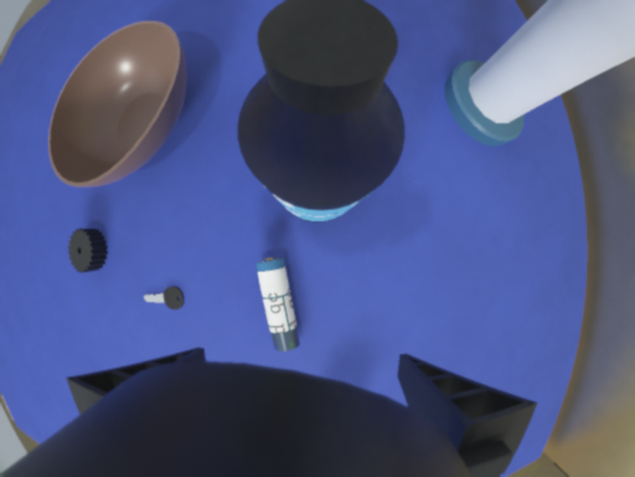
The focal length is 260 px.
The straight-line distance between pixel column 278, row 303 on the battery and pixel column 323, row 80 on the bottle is 16.3 cm.
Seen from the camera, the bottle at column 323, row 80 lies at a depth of 4.3 cm.
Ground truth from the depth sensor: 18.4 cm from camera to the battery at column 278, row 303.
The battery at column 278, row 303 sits 18.4 cm from the camera.
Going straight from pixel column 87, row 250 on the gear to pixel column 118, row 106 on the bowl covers 14.9 cm.
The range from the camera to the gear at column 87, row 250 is 17.9 cm.
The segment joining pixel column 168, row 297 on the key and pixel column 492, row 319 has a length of 30.2 cm.
